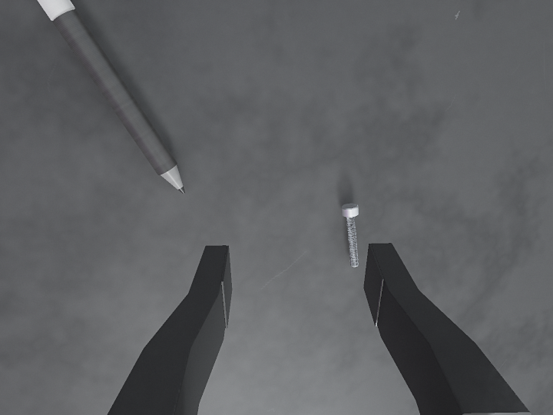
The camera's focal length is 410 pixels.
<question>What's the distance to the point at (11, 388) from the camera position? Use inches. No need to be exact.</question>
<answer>Roughly 8 inches.</answer>
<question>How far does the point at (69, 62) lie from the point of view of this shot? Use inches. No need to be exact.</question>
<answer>Roughly 7 inches.</answer>
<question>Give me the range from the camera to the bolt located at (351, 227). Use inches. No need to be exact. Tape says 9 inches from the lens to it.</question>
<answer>9 inches.</answer>
